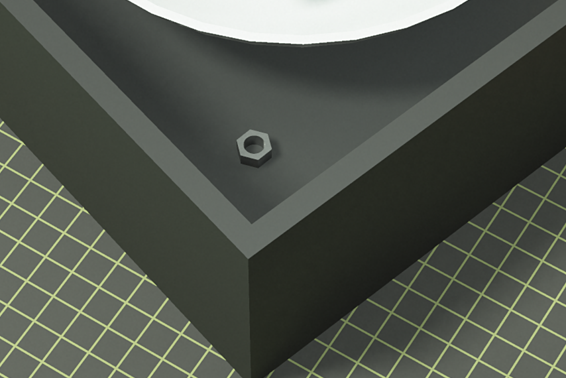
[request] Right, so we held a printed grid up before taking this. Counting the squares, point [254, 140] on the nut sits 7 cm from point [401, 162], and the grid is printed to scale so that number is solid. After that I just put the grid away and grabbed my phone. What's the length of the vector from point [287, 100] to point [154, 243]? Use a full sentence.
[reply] The Euclidean distance from point [287, 100] to point [154, 243] measures 6.4 cm.
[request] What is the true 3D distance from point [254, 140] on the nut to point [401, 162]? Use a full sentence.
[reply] Going straight from point [254, 140] on the nut to point [401, 162] covers 7 cm.
